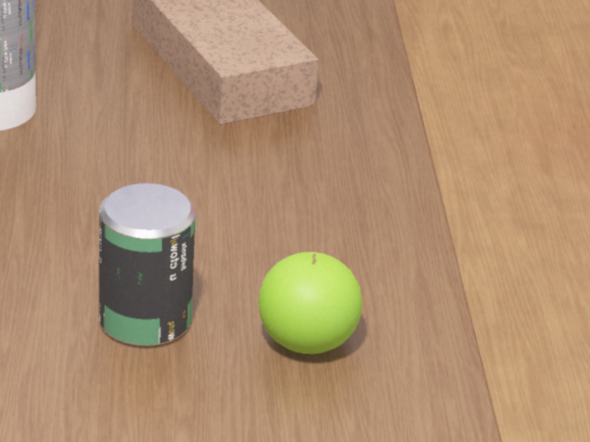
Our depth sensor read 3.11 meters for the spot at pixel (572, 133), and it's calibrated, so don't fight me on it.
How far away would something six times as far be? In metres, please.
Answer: 18.66 meters
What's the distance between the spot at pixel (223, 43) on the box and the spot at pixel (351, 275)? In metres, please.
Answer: Around 0.41 meters
